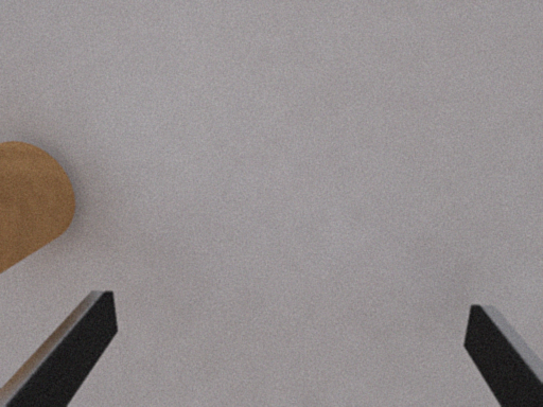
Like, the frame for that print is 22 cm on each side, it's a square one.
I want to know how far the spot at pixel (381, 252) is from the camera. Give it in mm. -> Along the camera's viewing axis, the spot at pixel (381, 252) is 96 millimetres out.
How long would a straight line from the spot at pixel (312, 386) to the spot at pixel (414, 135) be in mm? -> Between the spot at pixel (312, 386) and the spot at pixel (414, 135), the distance is 70 millimetres.
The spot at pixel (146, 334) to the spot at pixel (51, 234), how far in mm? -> In the real scene, the spot at pixel (146, 334) and the spot at pixel (51, 234) are separated by 37 millimetres, point to point.
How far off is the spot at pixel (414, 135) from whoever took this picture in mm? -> The camera depth at the spot at pixel (414, 135) is 87 millimetres.
